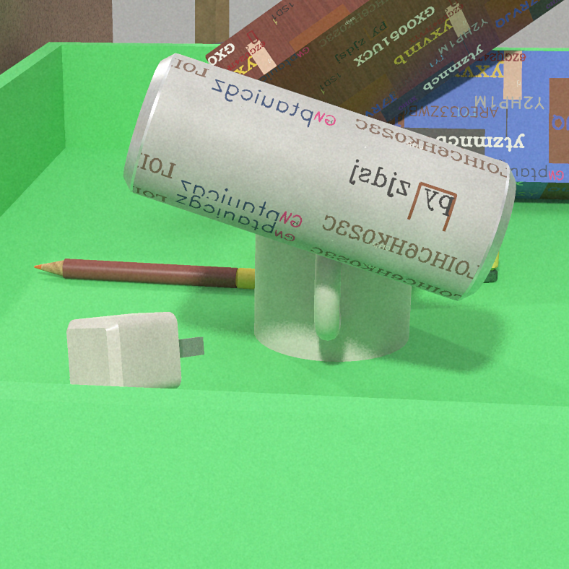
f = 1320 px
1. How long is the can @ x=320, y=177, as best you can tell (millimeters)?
about 133 mm
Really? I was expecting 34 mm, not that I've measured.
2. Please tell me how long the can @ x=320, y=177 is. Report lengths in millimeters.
about 133 mm
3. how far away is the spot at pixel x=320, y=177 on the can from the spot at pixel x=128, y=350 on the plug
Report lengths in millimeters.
about 91 mm
